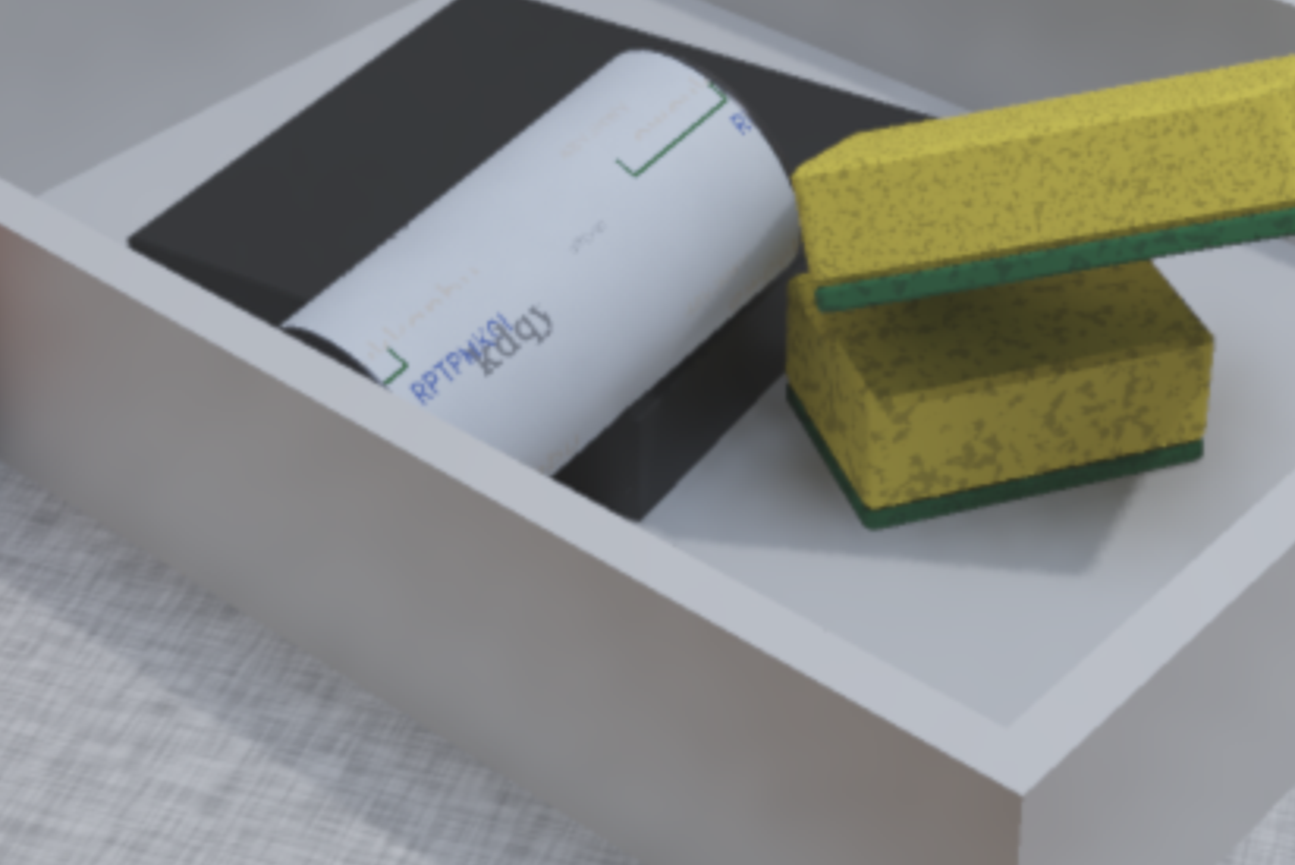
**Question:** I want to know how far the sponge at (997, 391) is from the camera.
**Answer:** 72.1 centimetres

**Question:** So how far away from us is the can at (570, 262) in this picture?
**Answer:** 69.6 centimetres

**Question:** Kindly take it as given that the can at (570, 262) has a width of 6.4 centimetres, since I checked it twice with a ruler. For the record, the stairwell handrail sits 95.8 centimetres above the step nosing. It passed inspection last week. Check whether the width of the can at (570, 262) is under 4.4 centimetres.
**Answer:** nope

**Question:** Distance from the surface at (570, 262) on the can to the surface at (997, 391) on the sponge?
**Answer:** 10.7 centimetres

